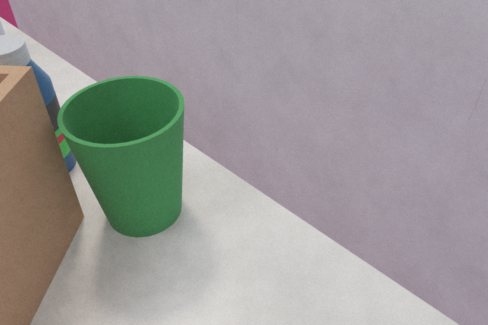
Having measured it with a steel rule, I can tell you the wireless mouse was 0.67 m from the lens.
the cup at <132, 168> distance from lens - 0.28 m
